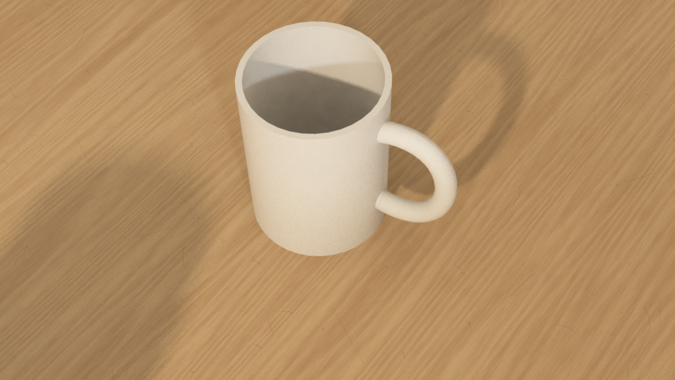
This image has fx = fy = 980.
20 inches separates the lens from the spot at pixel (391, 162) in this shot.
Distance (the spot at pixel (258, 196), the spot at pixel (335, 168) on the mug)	2.2 inches
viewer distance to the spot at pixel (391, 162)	20 inches
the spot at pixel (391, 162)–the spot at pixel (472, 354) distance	4.5 inches
